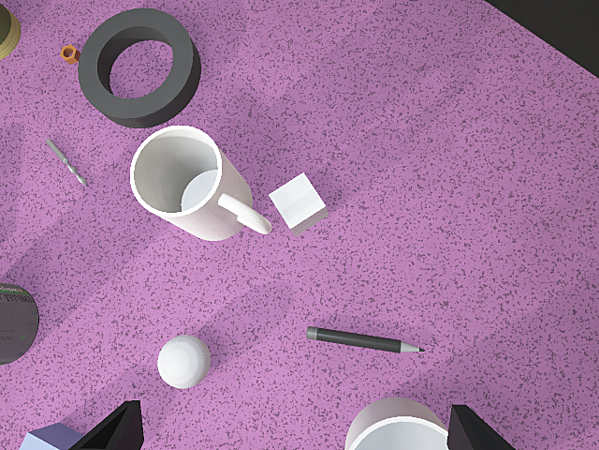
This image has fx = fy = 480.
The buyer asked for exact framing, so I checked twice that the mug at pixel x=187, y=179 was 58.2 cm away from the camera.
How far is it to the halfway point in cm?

29.1 cm

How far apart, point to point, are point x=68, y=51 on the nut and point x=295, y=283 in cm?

roughly 44 cm

